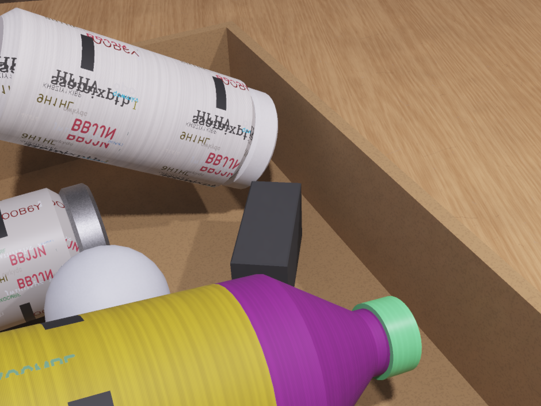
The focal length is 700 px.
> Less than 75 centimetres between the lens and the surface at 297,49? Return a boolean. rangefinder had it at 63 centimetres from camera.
True
